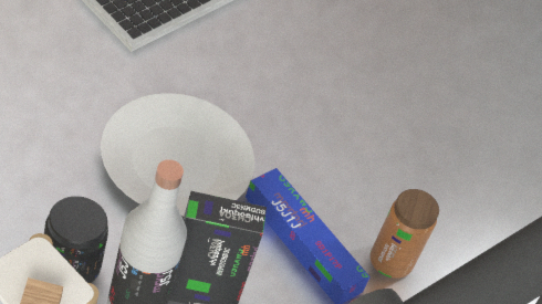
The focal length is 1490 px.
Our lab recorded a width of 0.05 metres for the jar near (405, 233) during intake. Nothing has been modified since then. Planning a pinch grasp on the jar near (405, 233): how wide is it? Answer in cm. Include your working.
Real span ~ 5.0 cm (from the question)
Answer: 5.0 cm
